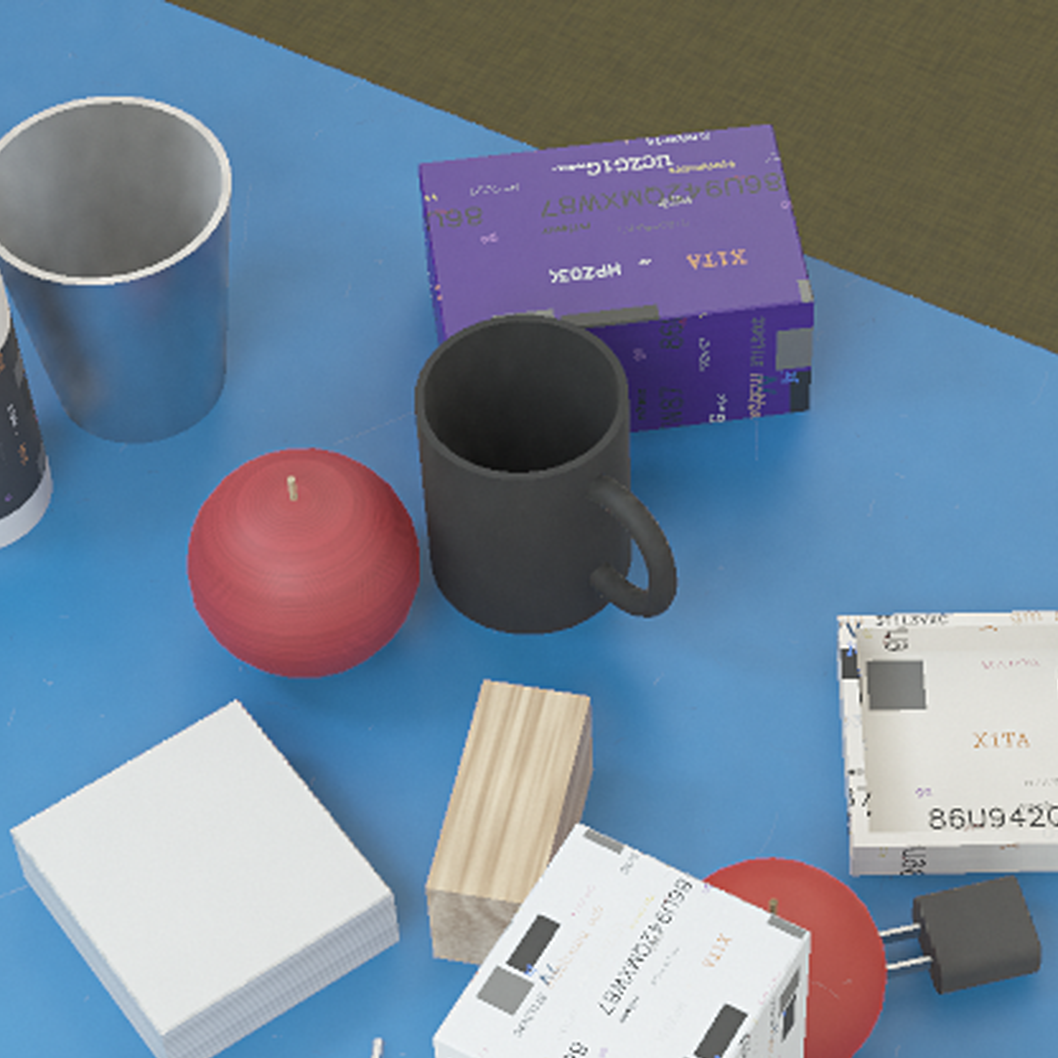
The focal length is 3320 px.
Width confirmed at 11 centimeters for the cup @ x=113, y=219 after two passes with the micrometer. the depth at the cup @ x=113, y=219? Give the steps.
Real span = 11.0 cm (given)
Edge pixels: (1, 269), (227, 269)
Span in pixels = 227 - 1 = 226 px
Distance = focal length * real span / span in pixels = 3320 * 11.0 / 226 = 161.6 cm
